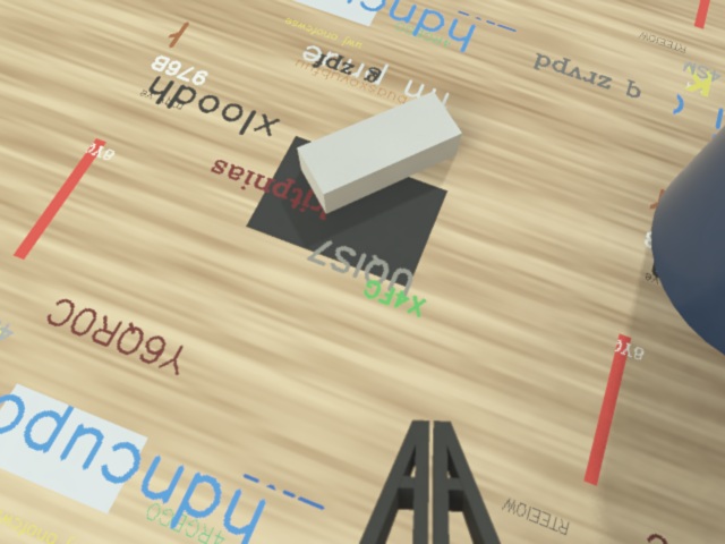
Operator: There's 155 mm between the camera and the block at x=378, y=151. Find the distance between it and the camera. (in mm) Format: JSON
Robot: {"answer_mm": 155}
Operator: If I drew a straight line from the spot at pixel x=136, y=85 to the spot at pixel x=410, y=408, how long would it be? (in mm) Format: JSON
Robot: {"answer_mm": 122}
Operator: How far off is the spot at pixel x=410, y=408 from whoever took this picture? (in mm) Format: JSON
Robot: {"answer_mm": 140}
